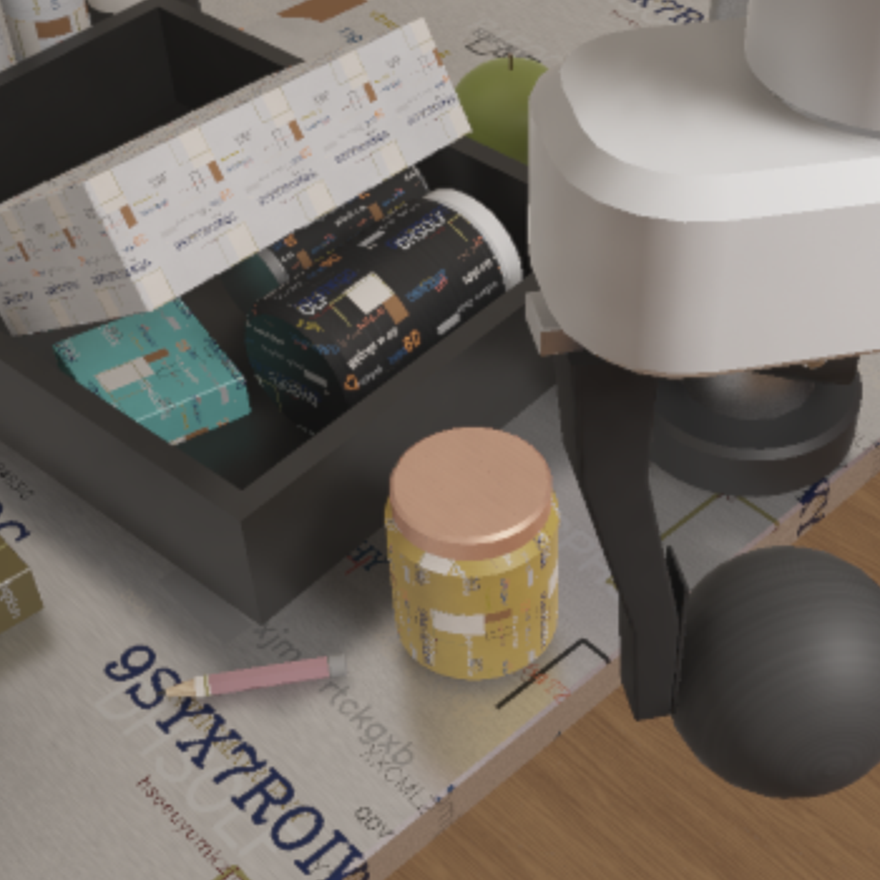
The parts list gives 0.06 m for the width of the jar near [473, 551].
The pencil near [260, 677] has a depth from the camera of 0.596 m.
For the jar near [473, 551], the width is 0.06 m.
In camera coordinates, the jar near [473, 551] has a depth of 0.55 m.
